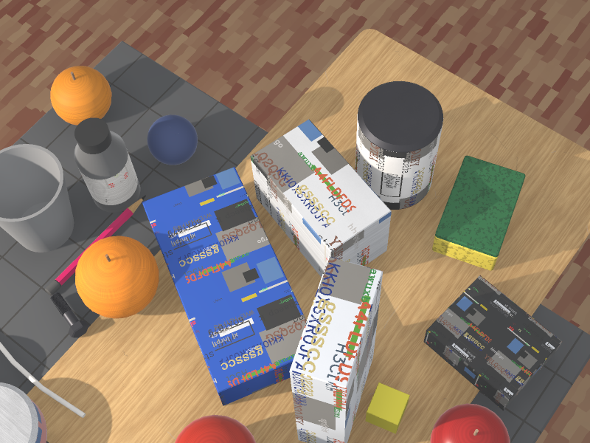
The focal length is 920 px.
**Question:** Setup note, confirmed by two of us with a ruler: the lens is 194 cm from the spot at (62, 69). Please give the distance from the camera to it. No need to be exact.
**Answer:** Depth: 194 cm.

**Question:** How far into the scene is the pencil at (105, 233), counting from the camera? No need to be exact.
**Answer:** The camera is 86 cm from the pencil at (105, 233).

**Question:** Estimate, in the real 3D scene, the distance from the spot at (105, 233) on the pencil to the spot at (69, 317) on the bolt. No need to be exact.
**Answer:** I get 9 cm.

